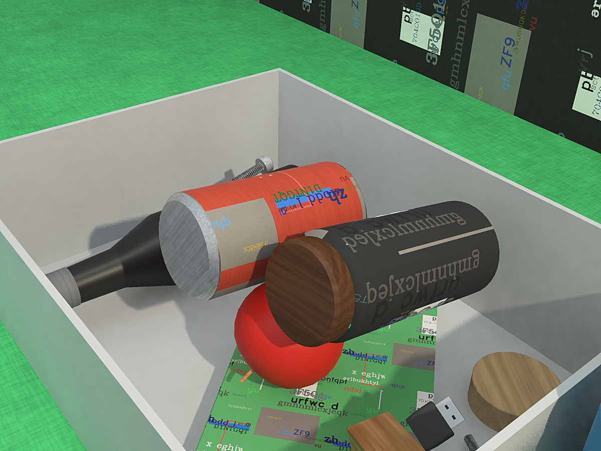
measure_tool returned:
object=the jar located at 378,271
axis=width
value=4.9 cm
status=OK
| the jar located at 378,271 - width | 4.9 cm |
